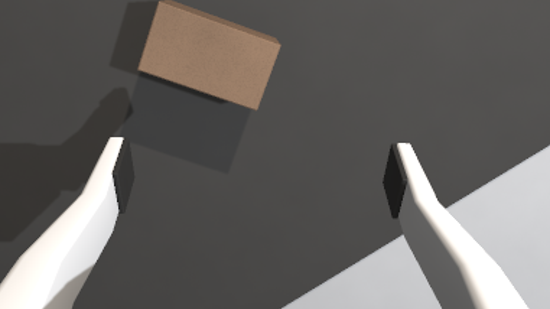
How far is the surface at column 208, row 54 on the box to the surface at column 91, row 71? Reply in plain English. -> The distance from the surface at column 208, row 54 on the box to the surface at column 91, row 71 is 10 centimetres.
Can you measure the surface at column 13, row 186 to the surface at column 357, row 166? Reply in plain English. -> In the real scene, the surface at column 13, row 186 and the surface at column 357, row 166 are separated by 25 centimetres, point to point.
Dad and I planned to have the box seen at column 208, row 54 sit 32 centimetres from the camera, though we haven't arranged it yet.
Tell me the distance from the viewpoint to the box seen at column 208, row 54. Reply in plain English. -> The camera sees the box seen at column 208, row 54 at a depth of 31 centimetres.
